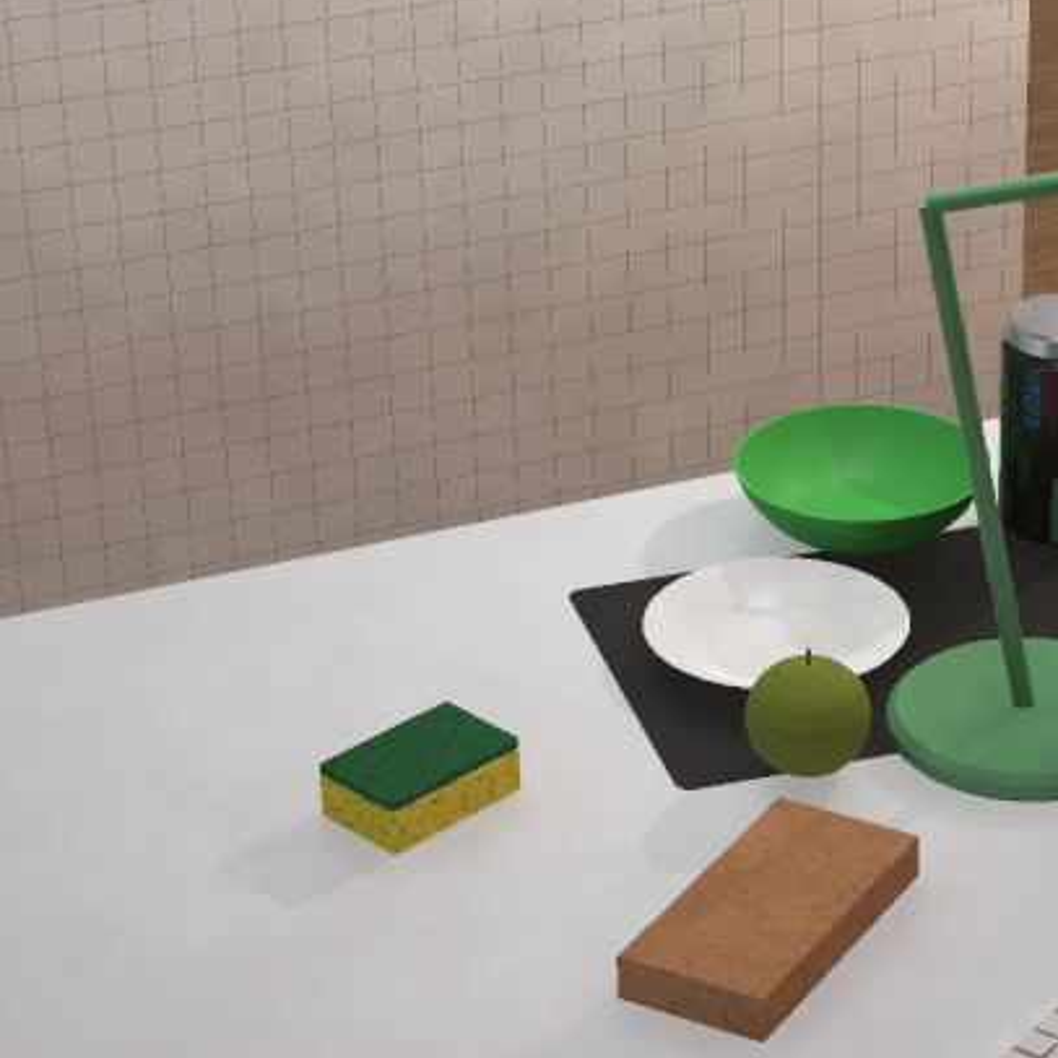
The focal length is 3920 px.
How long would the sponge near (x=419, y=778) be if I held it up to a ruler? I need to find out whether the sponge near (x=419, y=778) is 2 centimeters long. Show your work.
Depth ≈ 208.3 cm
Edges: (335, 820), (509, 733)
Size in the image = sqrt((509 - 335)^2 + (820 - 733)^2) = 195 px
True size = depth * size in the image / focal length = 208.3 * 195 / 3920 = 10.4 cm
